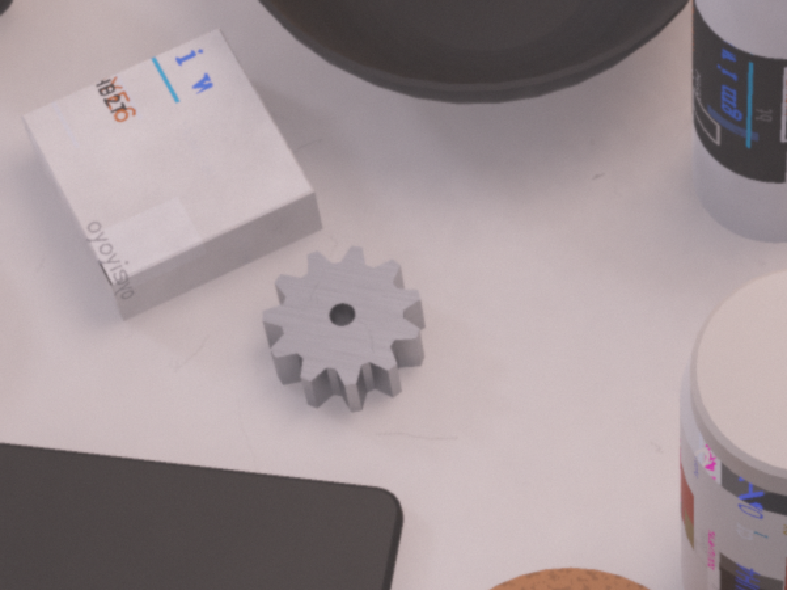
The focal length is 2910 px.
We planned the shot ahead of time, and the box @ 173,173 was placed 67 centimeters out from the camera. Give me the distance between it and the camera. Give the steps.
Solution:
Depth ≈ 67.0 cm (from the question)
So the depth is 67.0 cm.
